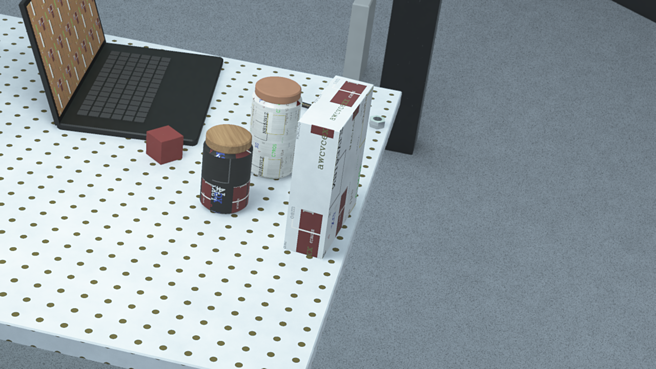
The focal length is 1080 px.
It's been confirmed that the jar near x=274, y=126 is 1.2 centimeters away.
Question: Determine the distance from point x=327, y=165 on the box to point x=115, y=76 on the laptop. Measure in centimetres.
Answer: approx. 62 centimeters

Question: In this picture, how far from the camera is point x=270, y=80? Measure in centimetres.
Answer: approx. 167 centimeters

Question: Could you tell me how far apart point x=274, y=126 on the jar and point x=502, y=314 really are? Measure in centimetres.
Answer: approx. 111 centimeters

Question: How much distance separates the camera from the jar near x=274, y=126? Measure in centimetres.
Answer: About 165 centimeters, going by the photo. Is 1.2 centimeters a typo?

